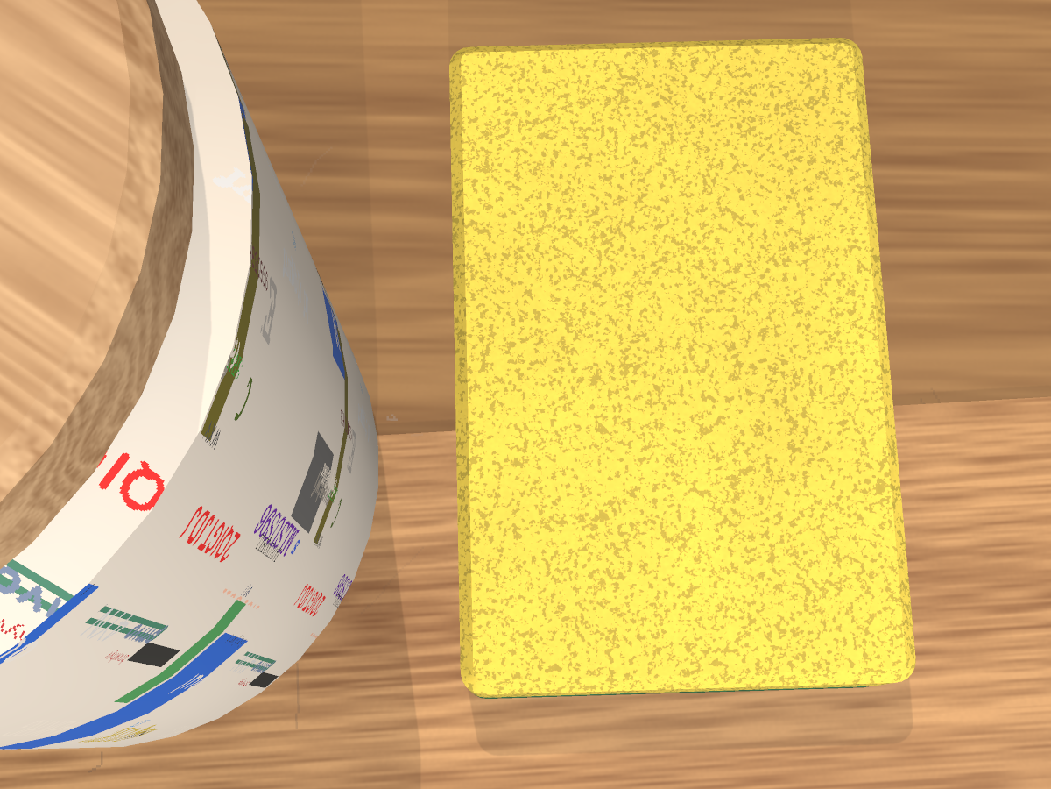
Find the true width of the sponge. 6.8 cm, roughly.
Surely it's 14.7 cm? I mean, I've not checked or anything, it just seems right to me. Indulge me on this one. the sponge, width About 6.8 cm across.
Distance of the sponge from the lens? Looks like 22.9 cm.
